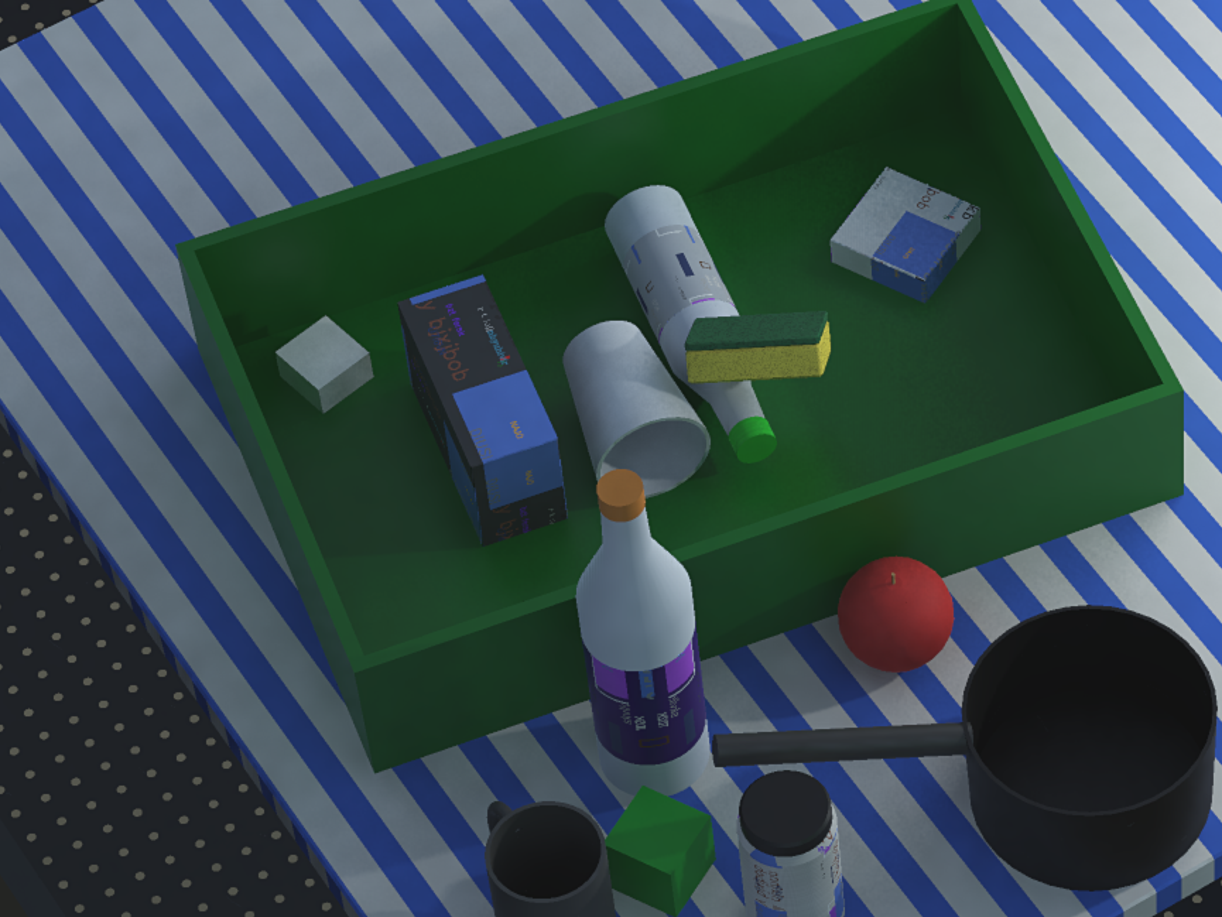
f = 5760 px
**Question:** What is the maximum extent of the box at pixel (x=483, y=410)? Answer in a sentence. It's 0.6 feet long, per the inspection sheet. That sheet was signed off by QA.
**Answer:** The true length of the box at pixel (x=483, y=410), not its pixel size, is 0.6 feet.

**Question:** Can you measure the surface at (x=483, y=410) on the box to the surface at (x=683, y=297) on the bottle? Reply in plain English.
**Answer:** Straight-line distance, the surface at (x=483, y=410) on the box to the surface at (x=683, y=297) on the bottle: 0.6 feet.

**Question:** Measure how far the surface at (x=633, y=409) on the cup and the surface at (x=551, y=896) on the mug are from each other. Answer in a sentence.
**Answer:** In the real scene, the surface at (x=633, y=409) on the cup and the surface at (x=551, y=896) on the mug are separated by 1.2 feet, point to point.

